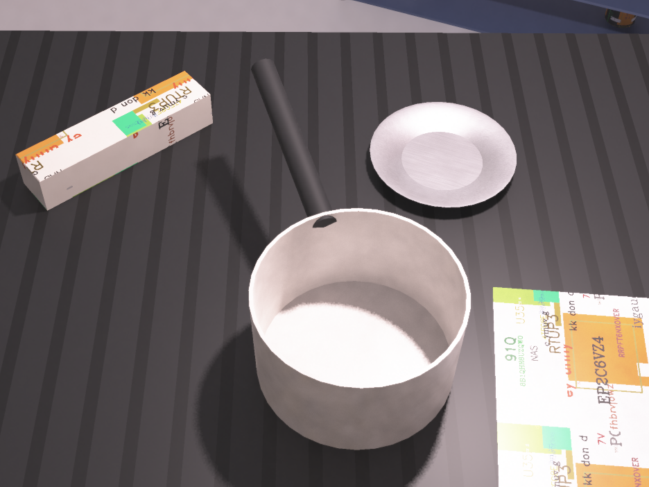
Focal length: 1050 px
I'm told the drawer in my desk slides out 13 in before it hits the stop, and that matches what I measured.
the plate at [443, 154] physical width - 6 in
